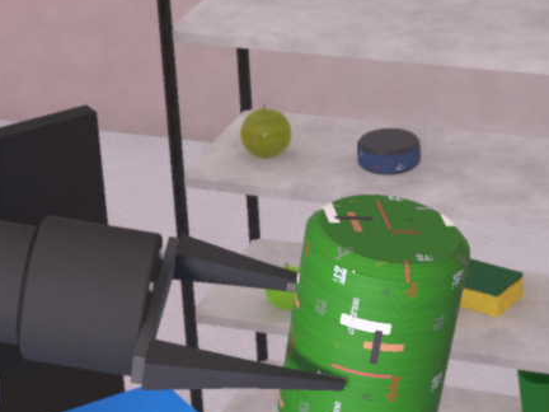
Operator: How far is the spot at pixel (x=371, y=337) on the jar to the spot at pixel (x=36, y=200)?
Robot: ~71.6 centimetres
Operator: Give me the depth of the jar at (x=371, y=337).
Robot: ~89.6 centimetres
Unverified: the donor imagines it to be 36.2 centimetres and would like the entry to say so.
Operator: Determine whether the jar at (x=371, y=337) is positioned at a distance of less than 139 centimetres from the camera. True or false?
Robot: True
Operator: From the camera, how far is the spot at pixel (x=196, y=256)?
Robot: ~98.1 centimetres
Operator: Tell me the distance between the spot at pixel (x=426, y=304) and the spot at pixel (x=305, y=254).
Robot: ~6.2 centimetres
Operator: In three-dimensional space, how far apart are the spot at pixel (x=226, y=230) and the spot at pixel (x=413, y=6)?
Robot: ~143.2 centimetres
